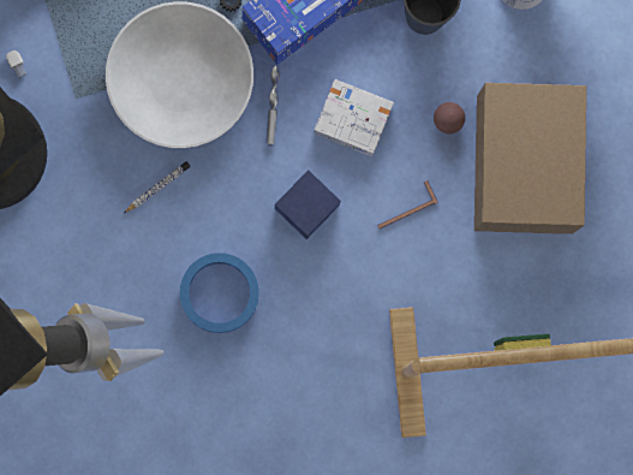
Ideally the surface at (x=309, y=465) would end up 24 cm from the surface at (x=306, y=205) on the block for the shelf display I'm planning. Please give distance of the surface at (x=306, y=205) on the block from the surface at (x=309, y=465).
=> 32 cm
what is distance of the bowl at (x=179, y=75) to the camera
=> 241 cm
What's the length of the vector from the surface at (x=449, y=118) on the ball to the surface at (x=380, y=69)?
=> 12 cm
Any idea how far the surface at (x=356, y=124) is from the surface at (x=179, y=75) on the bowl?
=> 23 cm
